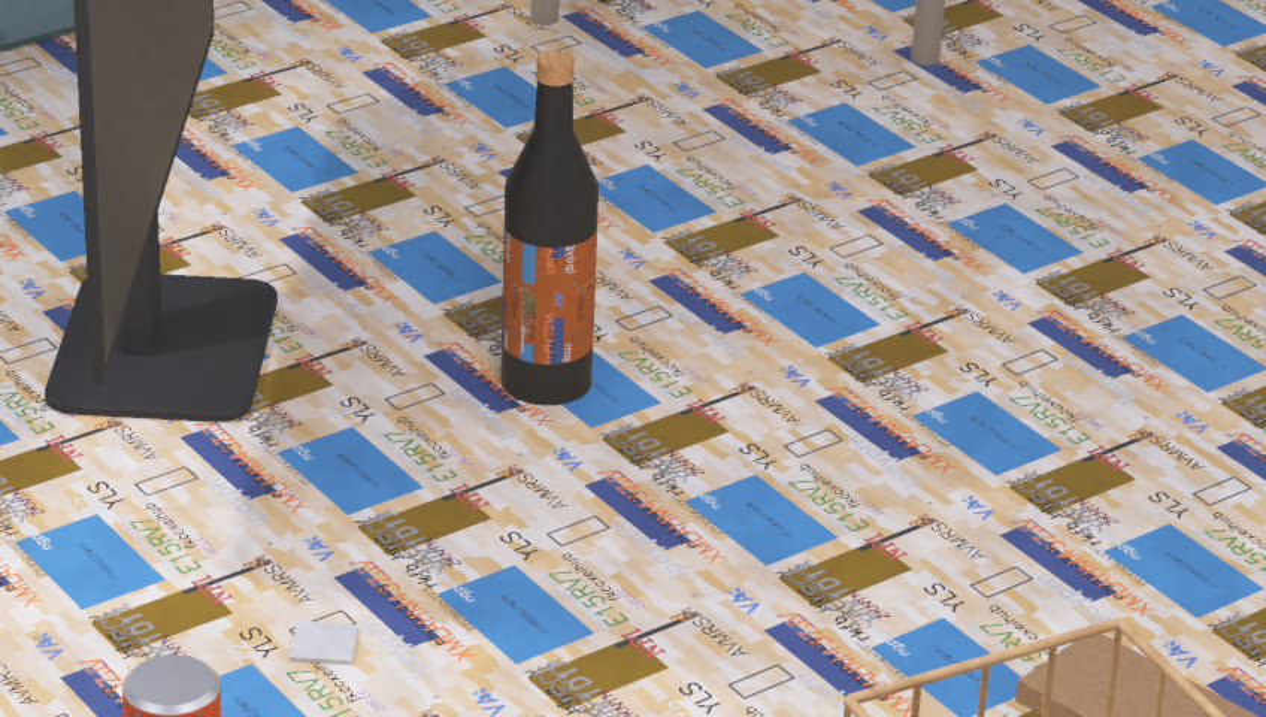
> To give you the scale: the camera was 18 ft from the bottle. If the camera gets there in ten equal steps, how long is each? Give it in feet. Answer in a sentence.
That comes to 1.8 ft.
